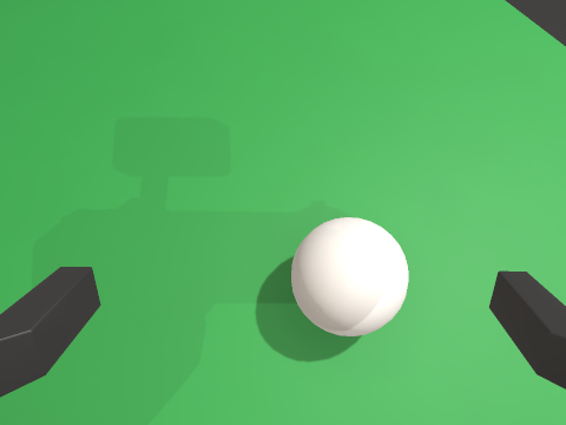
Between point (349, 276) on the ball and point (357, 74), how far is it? About 20.7 cm
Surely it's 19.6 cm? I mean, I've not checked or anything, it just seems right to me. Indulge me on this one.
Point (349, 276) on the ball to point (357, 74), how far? About 20.7 cm
